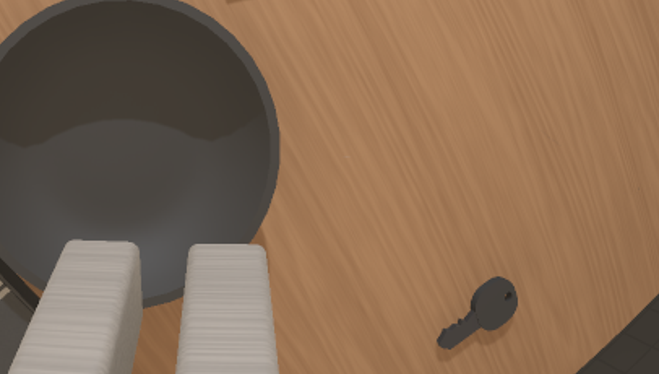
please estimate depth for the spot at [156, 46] 0.18 m
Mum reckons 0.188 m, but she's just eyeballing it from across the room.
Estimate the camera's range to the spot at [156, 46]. 0.18 m
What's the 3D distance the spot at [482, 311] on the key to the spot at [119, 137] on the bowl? 0.153 m
